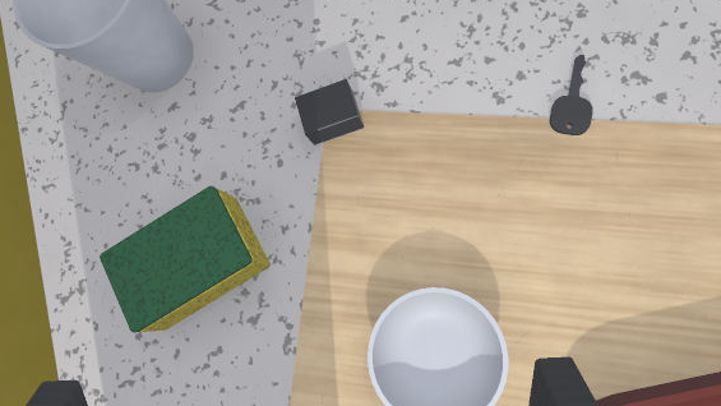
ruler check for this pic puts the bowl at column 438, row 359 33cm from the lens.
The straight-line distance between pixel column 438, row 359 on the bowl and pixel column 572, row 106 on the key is 19cm.
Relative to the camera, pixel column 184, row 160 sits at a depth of 40cm.
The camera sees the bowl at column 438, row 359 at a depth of 33cm.
